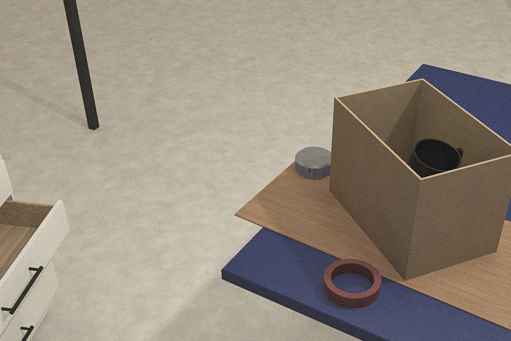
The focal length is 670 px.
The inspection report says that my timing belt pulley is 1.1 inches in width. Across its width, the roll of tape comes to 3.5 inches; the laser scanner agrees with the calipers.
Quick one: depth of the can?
50.9 inches
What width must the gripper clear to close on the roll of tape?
3.5 inches
